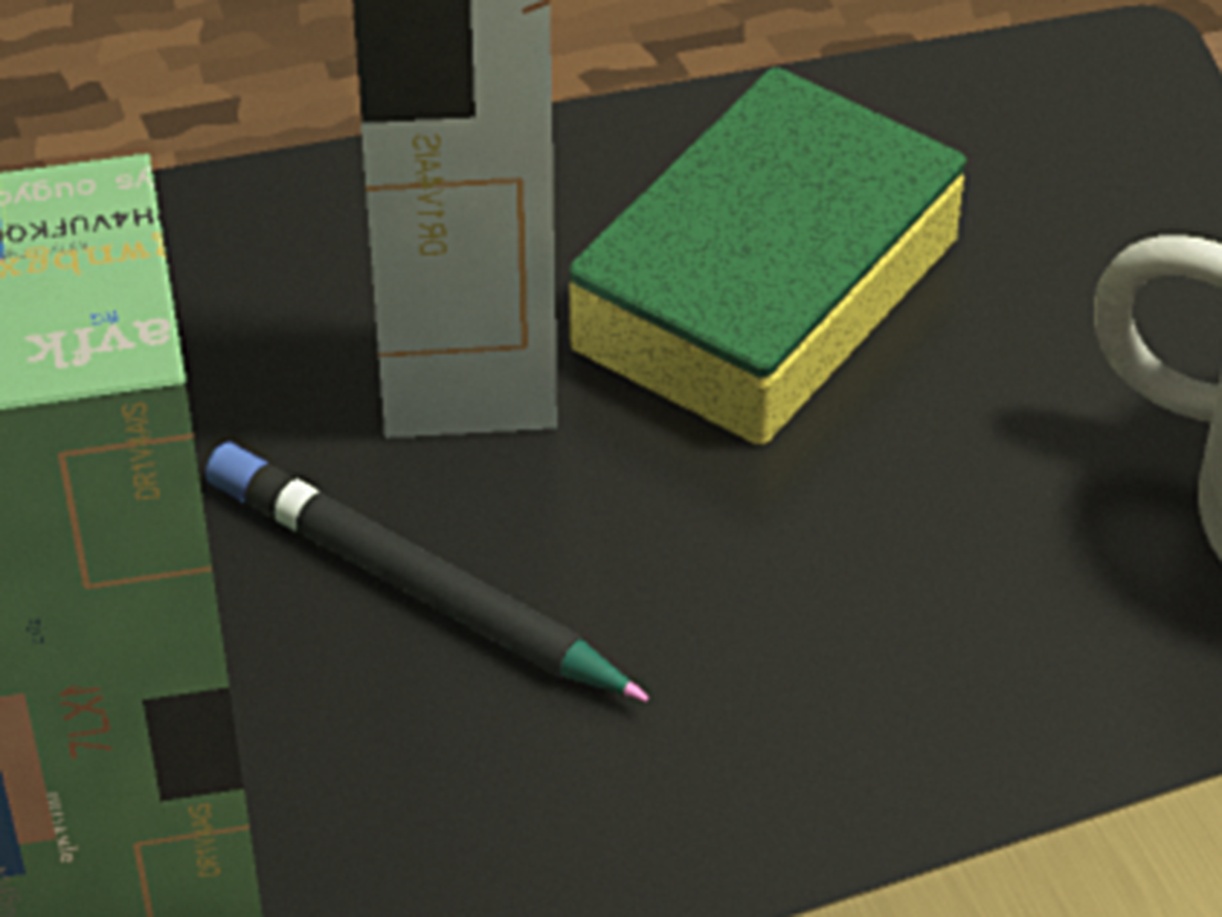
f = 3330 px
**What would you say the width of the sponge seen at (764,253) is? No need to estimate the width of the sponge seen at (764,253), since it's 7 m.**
7 m can't be right. It looks like about 7 centimeters.

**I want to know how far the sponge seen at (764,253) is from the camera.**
Somewhere near 89.2 centimeters.

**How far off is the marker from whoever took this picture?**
85.3 centimeters.

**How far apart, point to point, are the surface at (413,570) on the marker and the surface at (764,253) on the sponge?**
13.2 centimeters or so.

